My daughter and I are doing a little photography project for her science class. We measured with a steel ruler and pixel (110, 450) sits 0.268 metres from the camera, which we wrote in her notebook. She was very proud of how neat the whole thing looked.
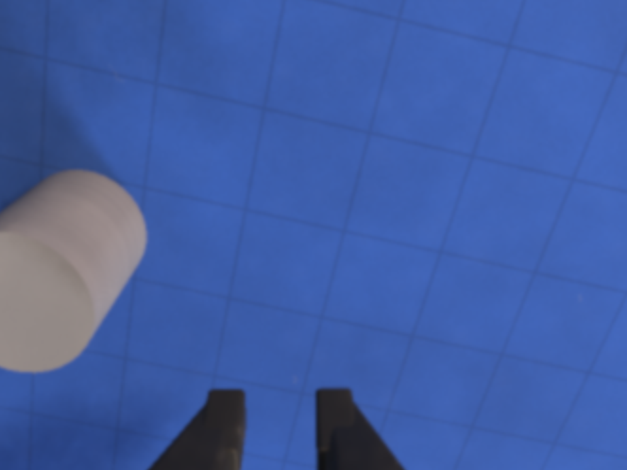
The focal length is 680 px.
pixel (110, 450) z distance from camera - 0.268 metres
